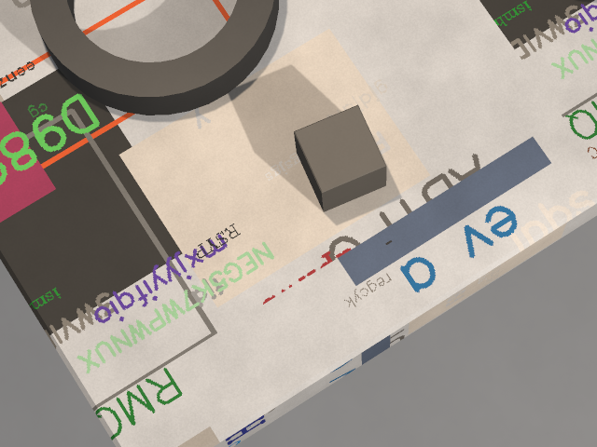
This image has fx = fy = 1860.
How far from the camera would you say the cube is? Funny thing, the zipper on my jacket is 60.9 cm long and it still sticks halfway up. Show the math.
True size ≈ 3.2 cm
Opposite edges: (306, 172), (375, 143)
Size in the image = sqrt((375 - 306)^2 + (172 - 143)^2) = 75 px
Depth = focal length * true size / size in the image = 1860 * 3.2 / 75 = 79.4 cm
